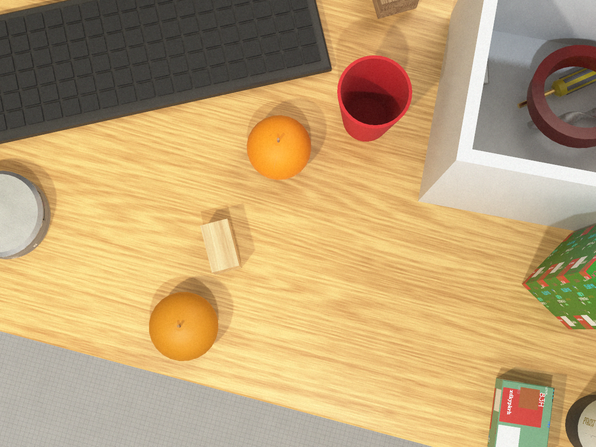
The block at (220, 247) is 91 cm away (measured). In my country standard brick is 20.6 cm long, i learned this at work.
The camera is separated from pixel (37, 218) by 91.6 cm.
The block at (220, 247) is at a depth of 91 cm.
